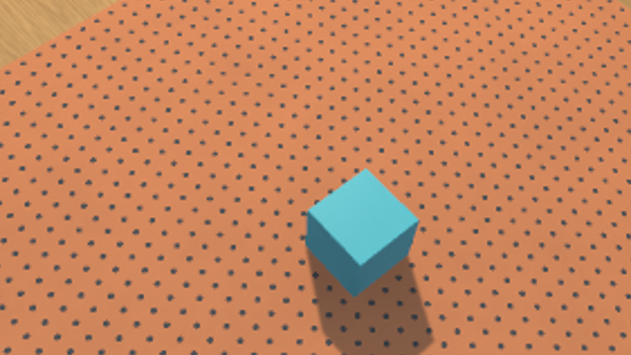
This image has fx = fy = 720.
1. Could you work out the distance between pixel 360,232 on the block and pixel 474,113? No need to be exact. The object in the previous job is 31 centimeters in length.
The distance is about 13 centimeters.
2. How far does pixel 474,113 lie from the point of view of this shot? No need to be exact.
Pixel 474,113 sits about 43 centimeters away.
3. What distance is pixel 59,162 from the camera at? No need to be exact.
It's roughly 40 centimeters from the lens.
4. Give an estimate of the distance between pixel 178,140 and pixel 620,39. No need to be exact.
It's about 29 centimeters.
